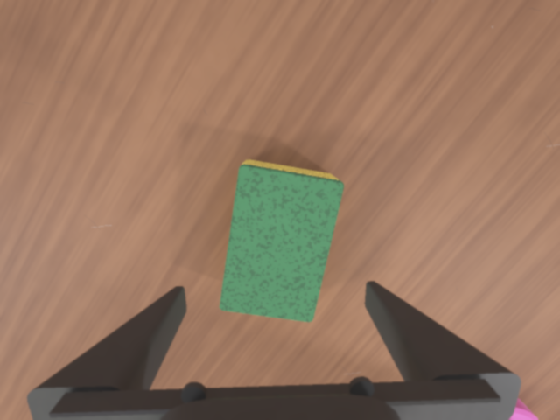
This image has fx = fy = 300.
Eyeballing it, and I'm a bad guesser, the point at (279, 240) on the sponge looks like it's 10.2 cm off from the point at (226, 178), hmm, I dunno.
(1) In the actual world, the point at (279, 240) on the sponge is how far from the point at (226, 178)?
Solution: Somewhere around 6.2 cm.
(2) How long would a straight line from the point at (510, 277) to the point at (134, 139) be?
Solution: It's about 30.7 cm.
